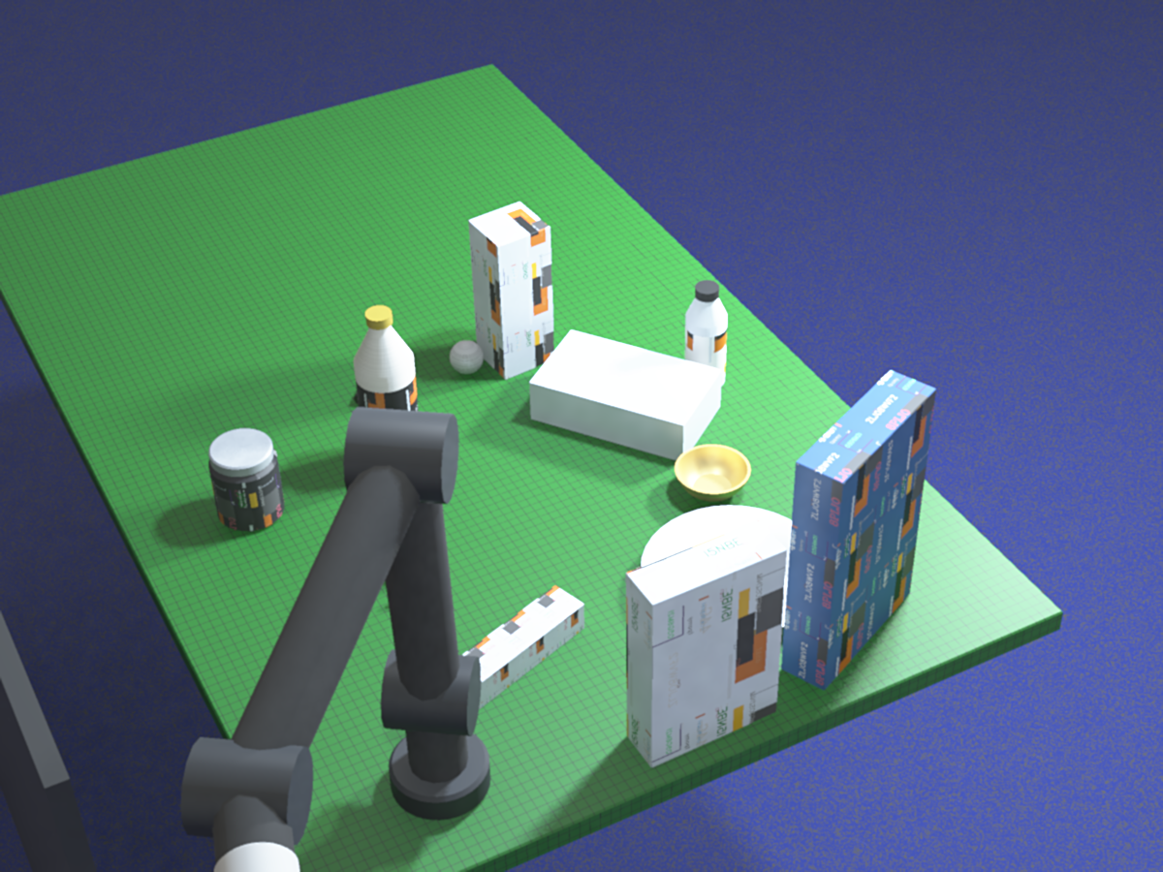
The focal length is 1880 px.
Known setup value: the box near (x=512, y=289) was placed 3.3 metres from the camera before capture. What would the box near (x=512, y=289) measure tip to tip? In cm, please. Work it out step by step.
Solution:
Depth: about 330.0 cm (your figure)
Endpoints: (508, 206), (519, 373)
Apparent span = sqrt((519 - 508)^2 + (373 - 206)^2) = 167 px
True span = depth * apparent span / focal length = 330.0 * 167 / 1880 = 29.3 cm
